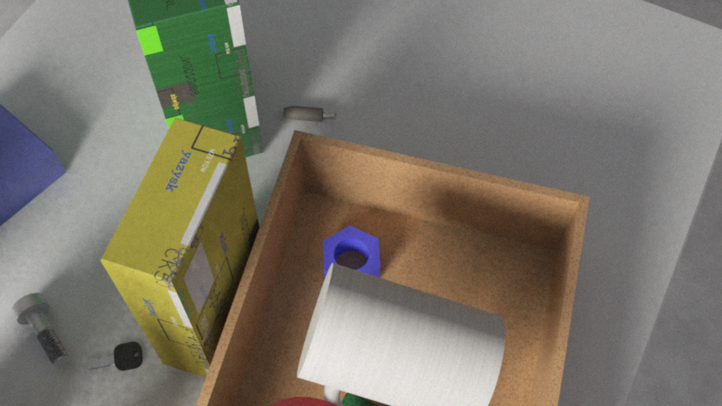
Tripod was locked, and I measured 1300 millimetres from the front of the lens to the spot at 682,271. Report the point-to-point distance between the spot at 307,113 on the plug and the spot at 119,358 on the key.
206 millimetres.
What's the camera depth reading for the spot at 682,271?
1300 millimetres.
